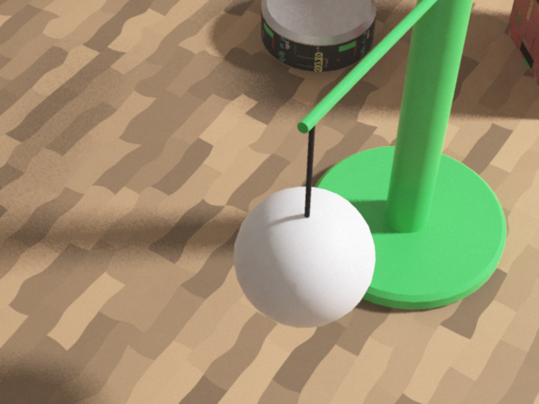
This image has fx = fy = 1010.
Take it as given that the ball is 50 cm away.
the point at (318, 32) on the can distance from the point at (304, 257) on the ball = 35 cm
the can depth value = 80.9 cm
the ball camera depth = 50 cm
